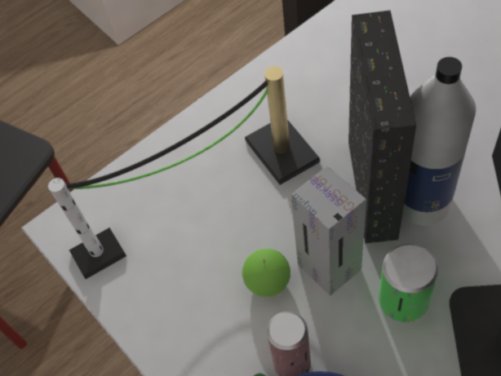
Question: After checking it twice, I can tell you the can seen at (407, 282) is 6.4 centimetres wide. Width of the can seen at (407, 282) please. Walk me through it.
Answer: True span ≈ 6.4 cm (your figure)
There's nothing to calculate: the width is 6.4 cm.
